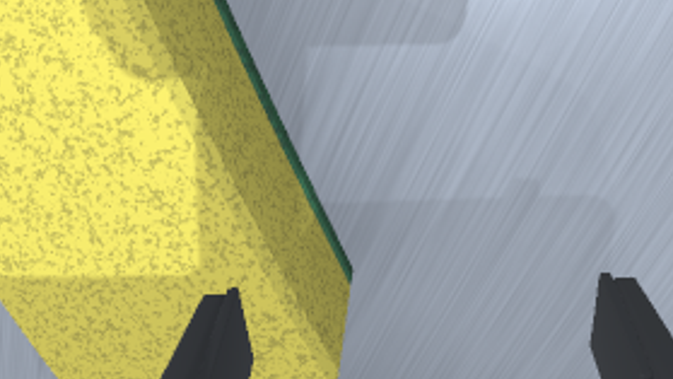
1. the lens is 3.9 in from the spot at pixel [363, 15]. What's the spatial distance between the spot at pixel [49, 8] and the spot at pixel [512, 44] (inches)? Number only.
2.5
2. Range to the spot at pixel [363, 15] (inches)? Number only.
3.9
